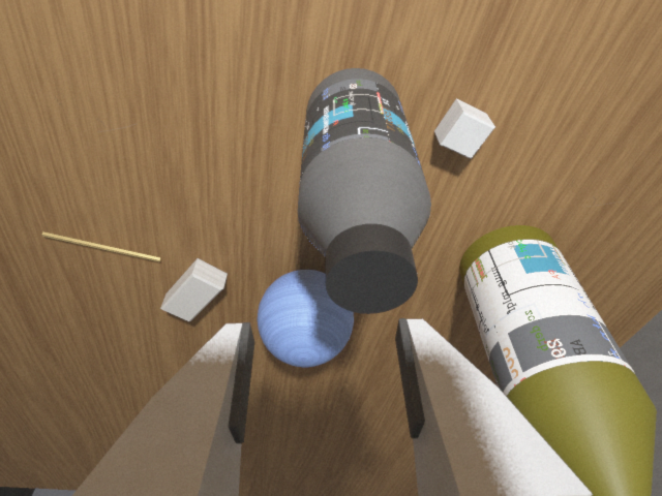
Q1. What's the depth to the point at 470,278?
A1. 0.282 m.

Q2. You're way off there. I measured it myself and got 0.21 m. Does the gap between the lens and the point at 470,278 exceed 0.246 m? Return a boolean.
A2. False

